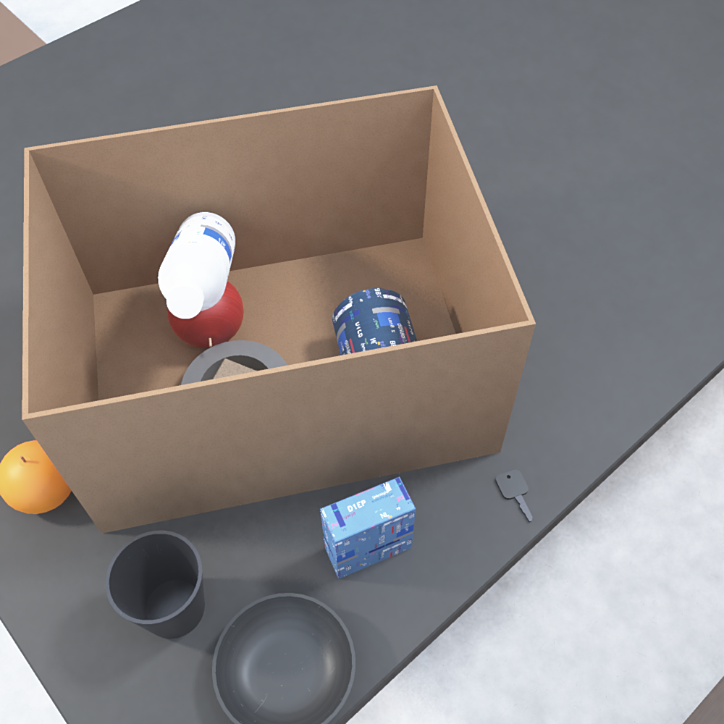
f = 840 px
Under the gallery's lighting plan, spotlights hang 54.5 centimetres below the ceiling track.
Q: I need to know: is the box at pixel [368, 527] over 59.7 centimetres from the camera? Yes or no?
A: Yes
